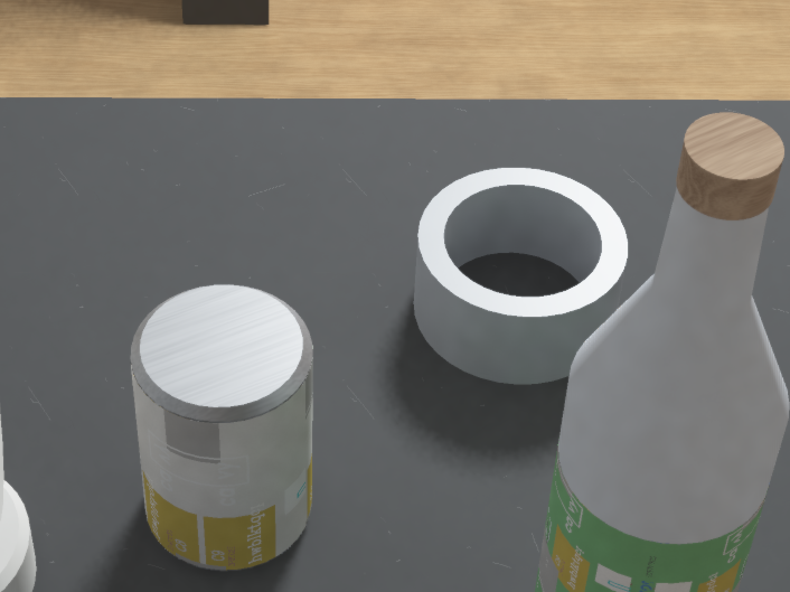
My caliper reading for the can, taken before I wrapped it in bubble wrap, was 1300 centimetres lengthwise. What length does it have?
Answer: I think there's been a mix-up: it looks like 12.5 centimetres, not 1300 centimetres.
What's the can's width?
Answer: about 7.1 centimetres
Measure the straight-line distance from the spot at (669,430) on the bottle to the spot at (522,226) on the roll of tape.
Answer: about 33.3 centimetres
